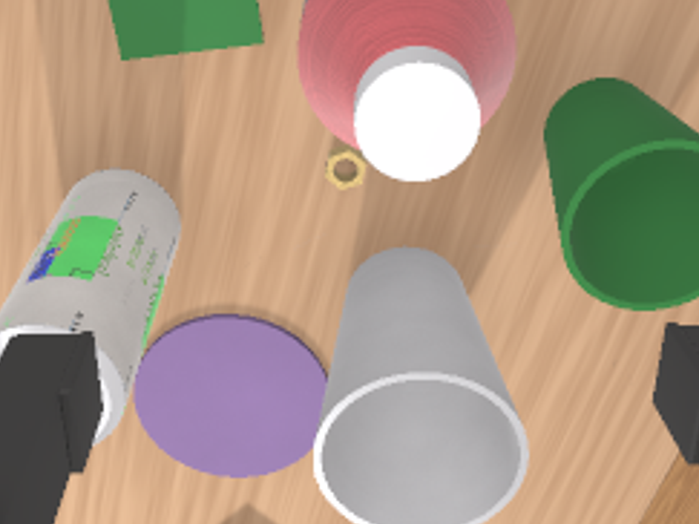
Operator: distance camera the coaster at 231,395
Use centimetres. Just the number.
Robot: 48
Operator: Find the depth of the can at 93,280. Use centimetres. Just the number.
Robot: 34.1
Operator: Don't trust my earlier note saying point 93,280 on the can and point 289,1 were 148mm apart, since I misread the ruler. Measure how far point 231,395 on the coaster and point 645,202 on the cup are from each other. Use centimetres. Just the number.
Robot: 21.5
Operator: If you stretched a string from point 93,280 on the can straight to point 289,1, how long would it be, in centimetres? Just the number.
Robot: 13.8
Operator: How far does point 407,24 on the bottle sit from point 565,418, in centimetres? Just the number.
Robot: 29.5
